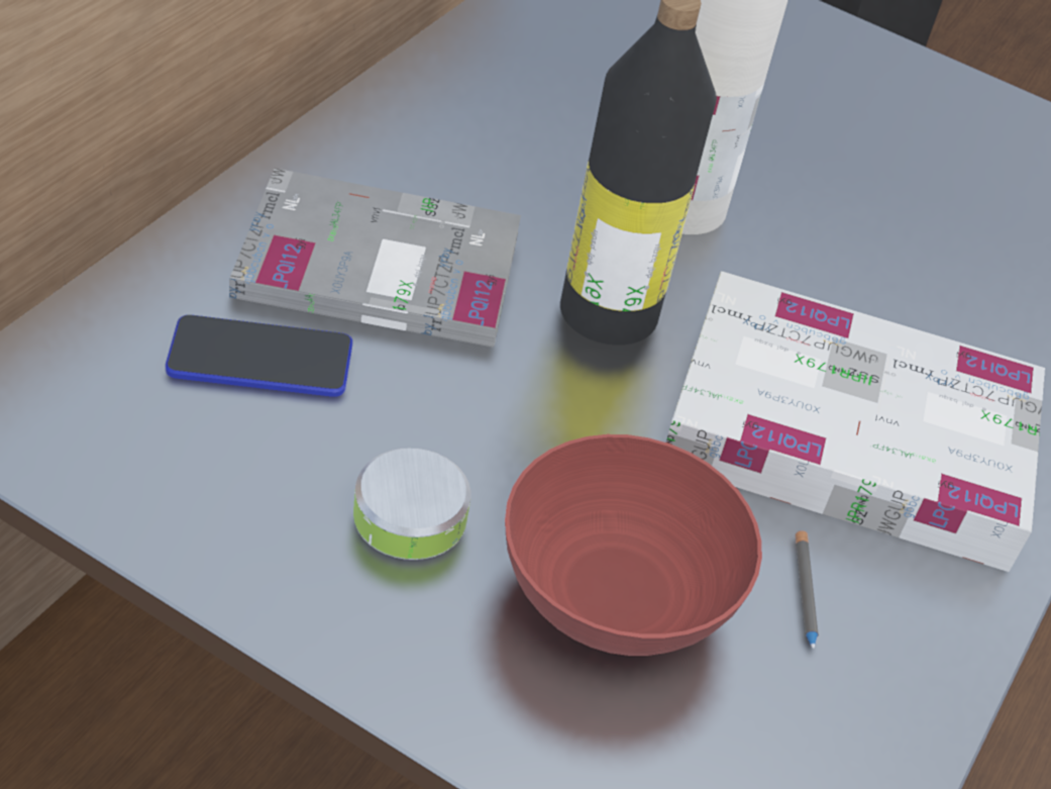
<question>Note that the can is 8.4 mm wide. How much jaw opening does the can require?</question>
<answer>Roughly 8.4cm. The 8.4 mm figure must have the wrong number or unit.</answer>
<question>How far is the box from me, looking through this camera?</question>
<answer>125.3cm</answer>
